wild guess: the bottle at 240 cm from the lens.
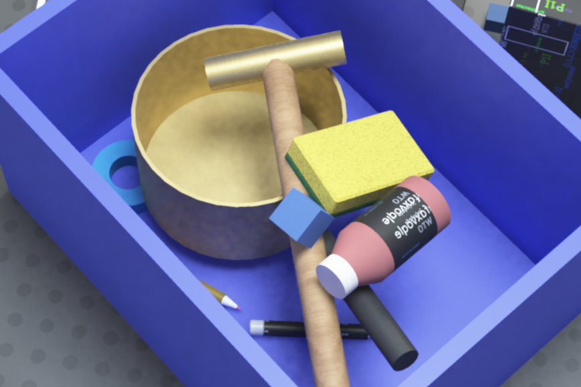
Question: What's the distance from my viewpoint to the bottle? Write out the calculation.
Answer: True size ≈ 4.6 cm
Edges: (361, 214), (401, 264)
Size in pixels = √((401 − 361)² + (264 − 214)²) = 64 px
Focal length ≈ 1560 px
Distance from the camera = focal length × true size / size in pixels = 1560 × 4.6 / 64 = 112.1 cm
